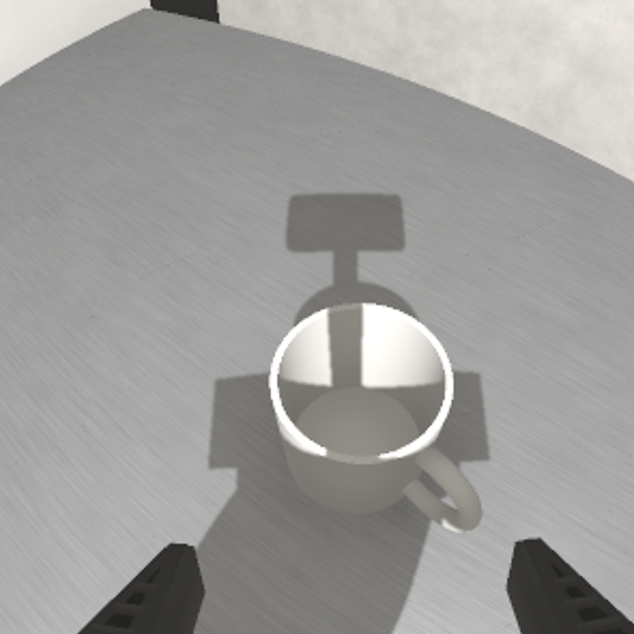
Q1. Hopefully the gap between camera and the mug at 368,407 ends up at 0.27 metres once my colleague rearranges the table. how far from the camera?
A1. Approximately 0.278 metres.

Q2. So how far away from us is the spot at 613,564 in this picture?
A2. 0.22 metres, roughly.

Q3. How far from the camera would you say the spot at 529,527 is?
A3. Approximately 0.237 metres.

